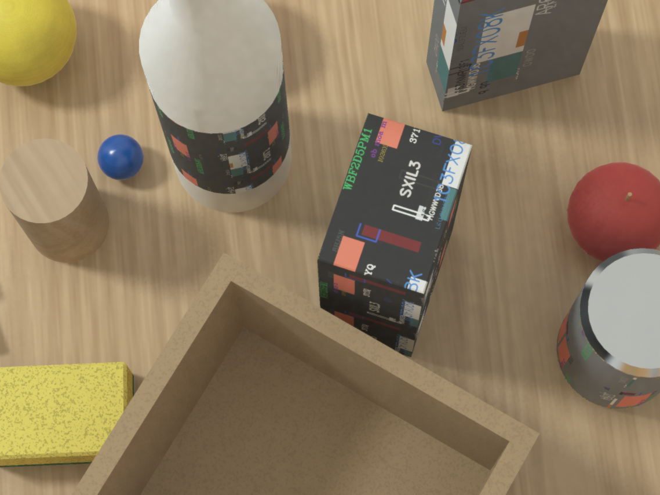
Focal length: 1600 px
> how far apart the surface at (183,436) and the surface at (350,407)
Around 10.4 centimeters.
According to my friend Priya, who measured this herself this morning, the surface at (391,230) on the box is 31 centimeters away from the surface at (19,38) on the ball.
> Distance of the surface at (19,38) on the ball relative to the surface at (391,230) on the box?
31 centimeters.
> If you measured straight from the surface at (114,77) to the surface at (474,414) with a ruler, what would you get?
Around 37.4 centimeters.
